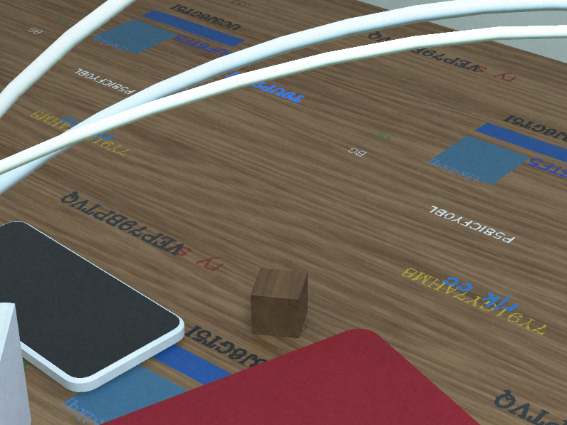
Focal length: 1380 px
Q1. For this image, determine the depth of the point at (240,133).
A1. Close to 84.7 centimetres.

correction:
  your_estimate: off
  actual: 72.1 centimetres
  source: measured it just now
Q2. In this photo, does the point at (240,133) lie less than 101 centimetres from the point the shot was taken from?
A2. Yes.

